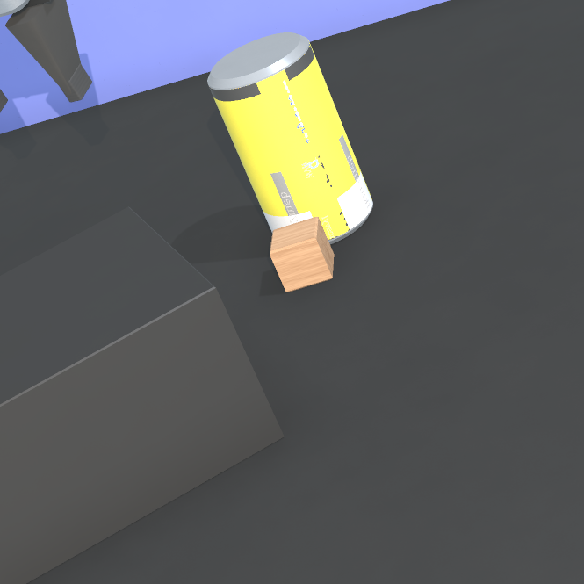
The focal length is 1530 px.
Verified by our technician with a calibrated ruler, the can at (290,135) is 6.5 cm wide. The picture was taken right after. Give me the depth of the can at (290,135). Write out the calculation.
Physical size ≈ 6.5 cm, as given
Edges: (242, 163), (341, 121)
Size in pixels = √((341 − 242)² + (163 − 121)²) = 108 px
Distance = focal length × physical size / size in pixels = 1530 × 6.5 / 108 = 92.1 cm
